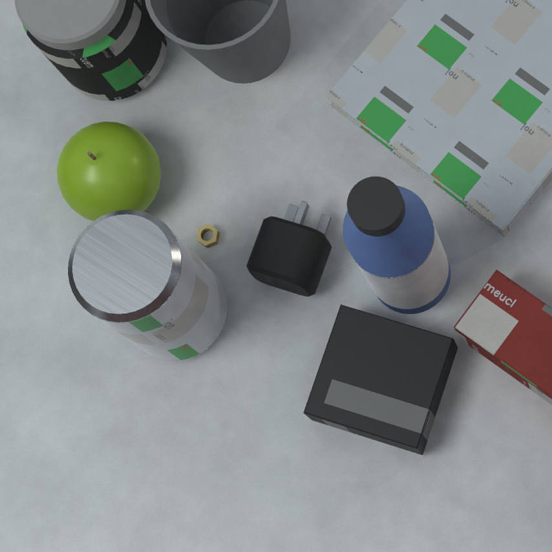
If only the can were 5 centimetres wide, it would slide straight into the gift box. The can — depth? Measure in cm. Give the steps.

Physical size: about 6.4 cm
Endpoints: (109, 325), (188, 246)
Apparent size = sqrt((188 - 109)^2 + (325 - 246)^2) = 112 px
Focal length: about 1610 px
Depth = focal length * physical size / apparent size = 1610 * 6.4 / 112 = 92.0 cm
